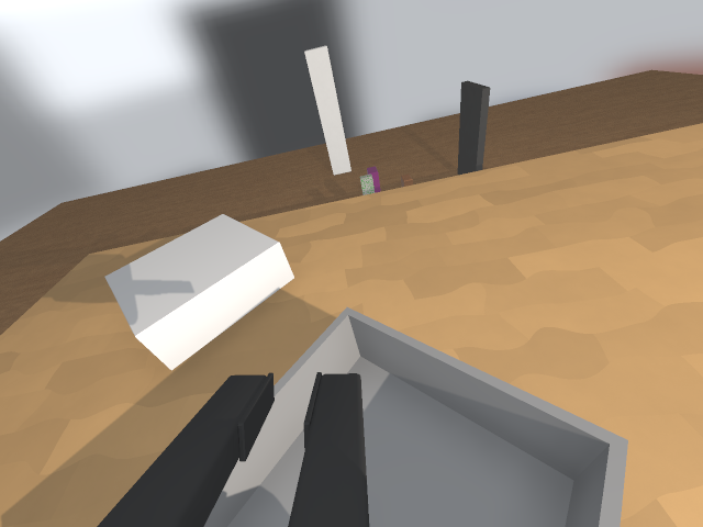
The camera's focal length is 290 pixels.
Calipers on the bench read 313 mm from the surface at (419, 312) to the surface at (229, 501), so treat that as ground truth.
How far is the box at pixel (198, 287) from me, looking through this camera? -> 447 mm.
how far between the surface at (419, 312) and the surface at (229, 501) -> 313 mm.
